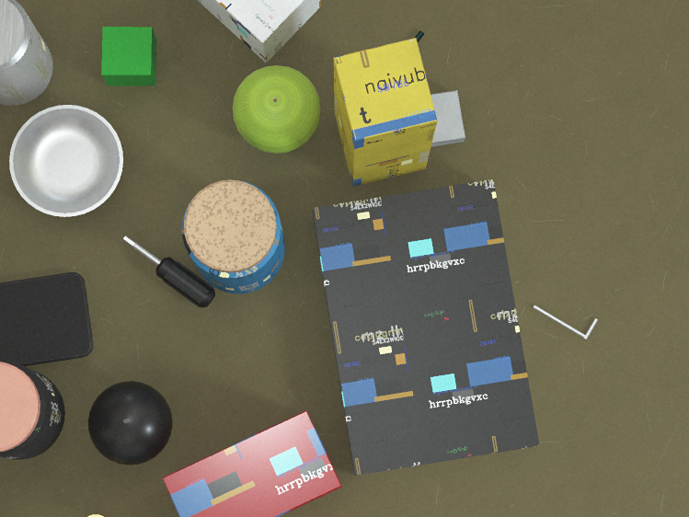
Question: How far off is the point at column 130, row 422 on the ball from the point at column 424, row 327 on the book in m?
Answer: approximately 0.25 m

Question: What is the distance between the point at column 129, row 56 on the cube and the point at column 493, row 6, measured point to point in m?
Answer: approximately 0.31 m

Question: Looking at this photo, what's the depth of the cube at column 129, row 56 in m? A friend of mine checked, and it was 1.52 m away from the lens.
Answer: 1.52 m

